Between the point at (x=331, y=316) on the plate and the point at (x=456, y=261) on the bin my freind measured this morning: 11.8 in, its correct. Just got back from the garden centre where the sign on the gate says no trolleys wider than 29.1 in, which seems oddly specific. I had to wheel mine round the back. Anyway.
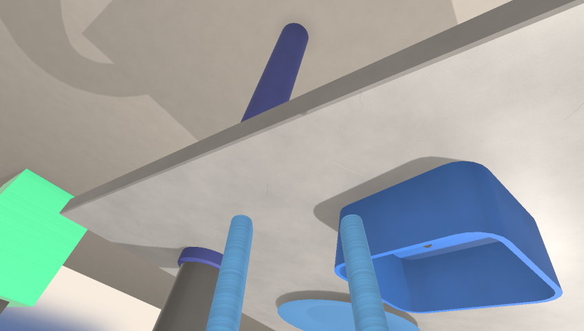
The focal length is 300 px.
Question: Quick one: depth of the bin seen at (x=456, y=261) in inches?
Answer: 10.9 in.

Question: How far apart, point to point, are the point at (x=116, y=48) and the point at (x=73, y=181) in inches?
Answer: 44.7 in.

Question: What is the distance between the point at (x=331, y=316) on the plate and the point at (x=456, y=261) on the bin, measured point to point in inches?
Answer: 11.8 in.

